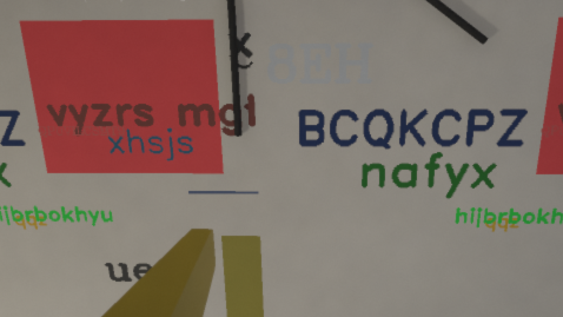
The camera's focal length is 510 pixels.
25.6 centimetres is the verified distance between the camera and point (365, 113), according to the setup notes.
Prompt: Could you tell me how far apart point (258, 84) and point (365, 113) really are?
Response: It comes to 5.6 centimetres.

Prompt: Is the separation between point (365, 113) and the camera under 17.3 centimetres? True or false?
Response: false

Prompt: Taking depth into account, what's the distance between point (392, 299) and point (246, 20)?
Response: 17.3 centimetres

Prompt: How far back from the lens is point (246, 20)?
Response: Depth: 24.5 centimetres.

